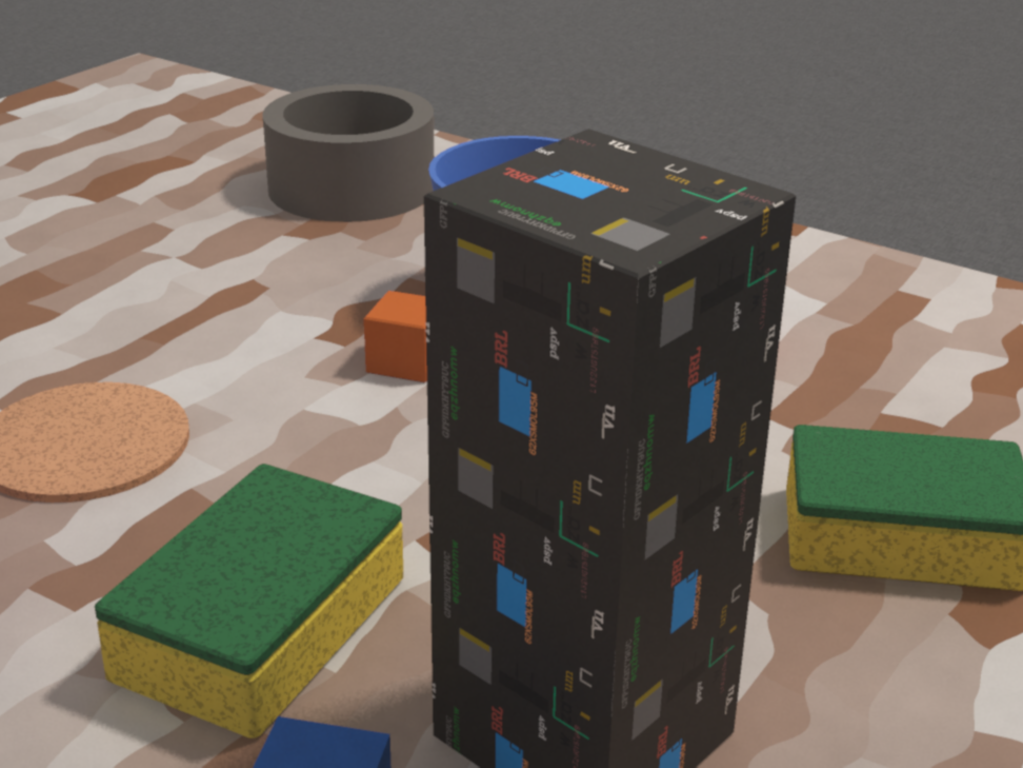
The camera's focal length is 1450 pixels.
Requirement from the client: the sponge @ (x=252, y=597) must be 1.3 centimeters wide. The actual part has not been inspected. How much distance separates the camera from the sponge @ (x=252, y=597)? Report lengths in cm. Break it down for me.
True size ≈ 7.0 cm
Endpoints: (183, 529), (327, 661)
Size in the image = √((327 - 183)² + (661 - 529)²) = 195 px
Distance = focal length · true size / size in the image = 1450 · 7.0 / 195 = 52.1 cm
